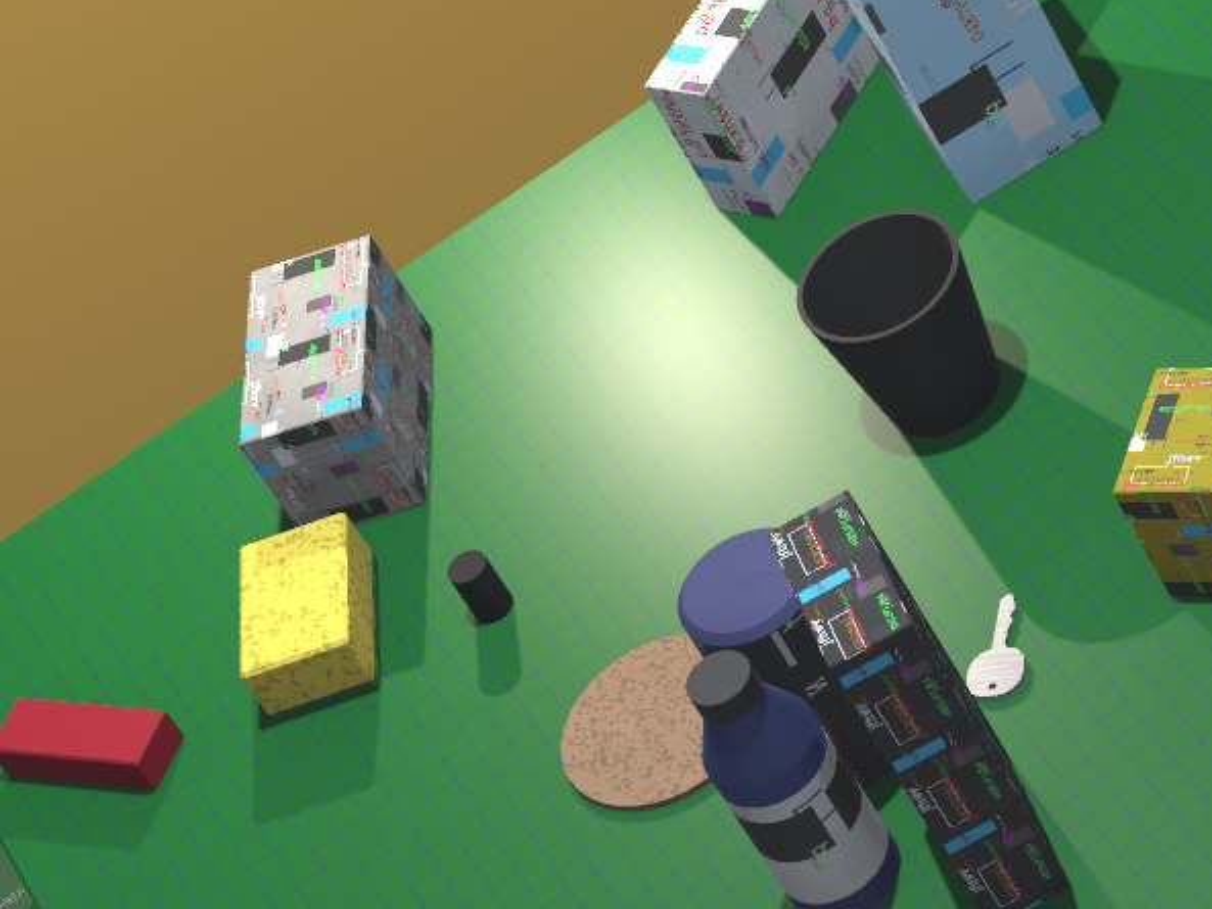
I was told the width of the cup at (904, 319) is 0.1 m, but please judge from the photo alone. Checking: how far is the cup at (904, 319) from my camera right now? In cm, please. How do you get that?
Physical span ≈ 7.2 cm
Endpoints: (830, 351), (976, 302)
Span in the image = √((976 − 830)² + (351 − 302)²) = 154 px
Focal length ≈ 6330 px
Distance = focal length × physical span ÷ span in the image = 6330 × 7.2 ÷ 154 = 295.9 cm
